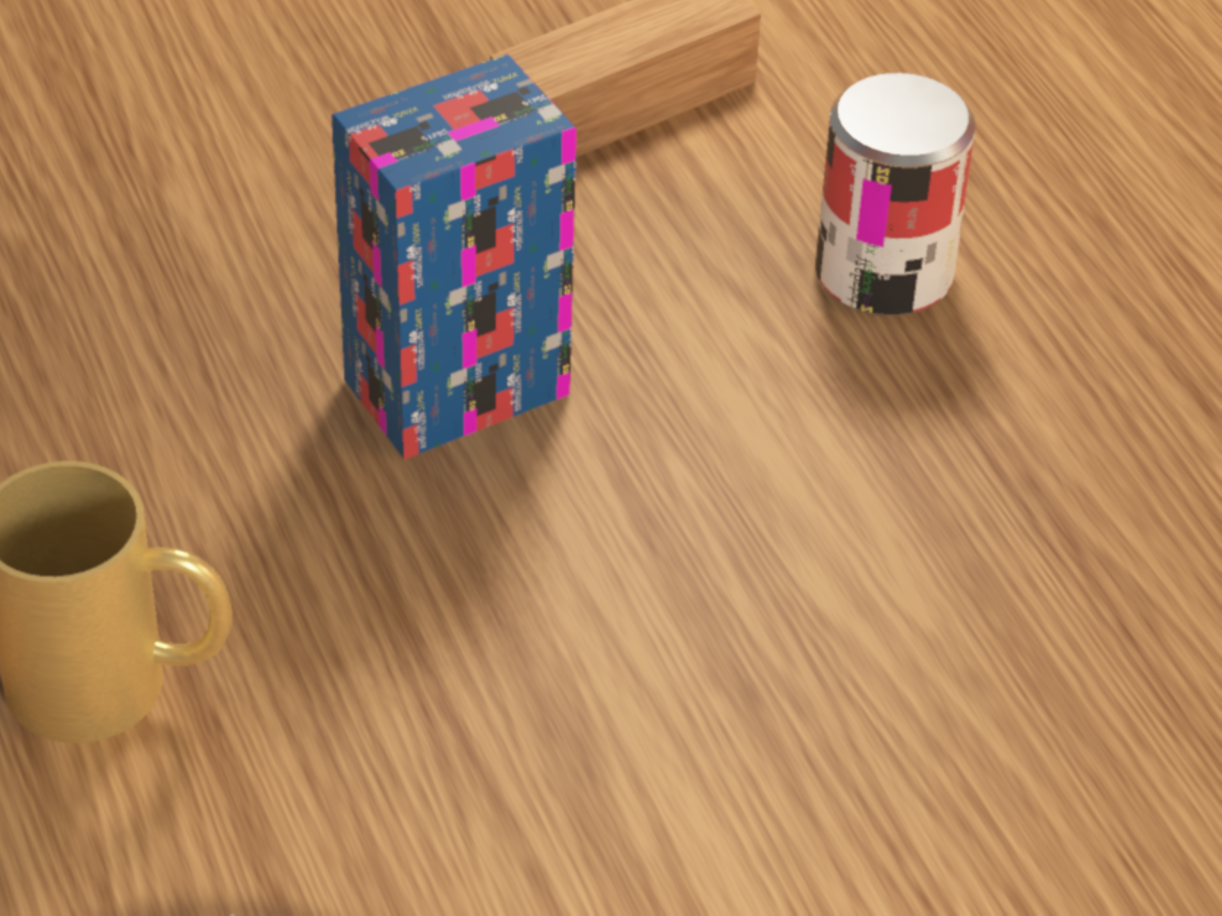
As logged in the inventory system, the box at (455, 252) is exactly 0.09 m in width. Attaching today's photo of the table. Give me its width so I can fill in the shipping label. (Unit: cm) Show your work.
Physical size: about 9.0 cm (as stated)
There's nothing to calculate: the width is 9.0 cm.
